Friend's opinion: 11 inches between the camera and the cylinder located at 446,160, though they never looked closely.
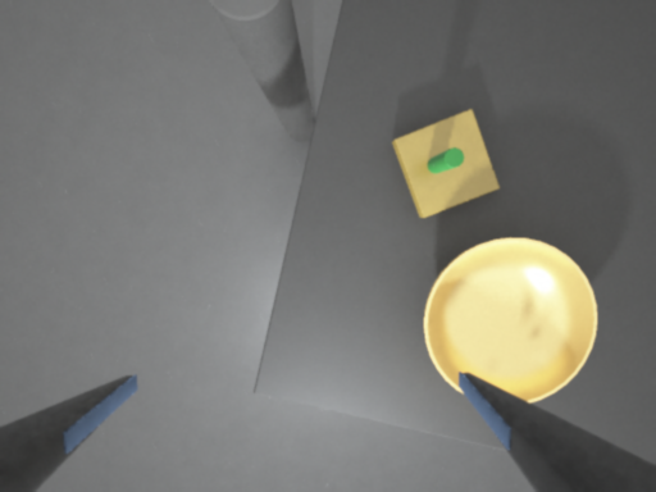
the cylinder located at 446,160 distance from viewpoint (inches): 14.6
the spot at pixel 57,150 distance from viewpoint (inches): 48.7
